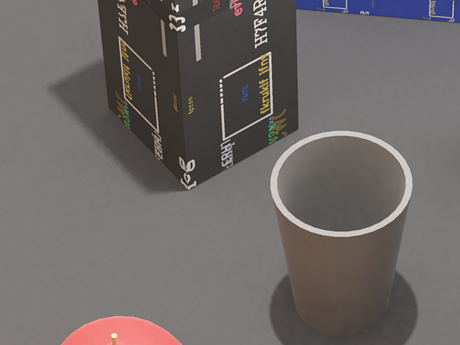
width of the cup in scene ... 0.06 metres.
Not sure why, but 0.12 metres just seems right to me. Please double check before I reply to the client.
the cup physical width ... 0.06 metres.
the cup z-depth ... 1.2 metres.
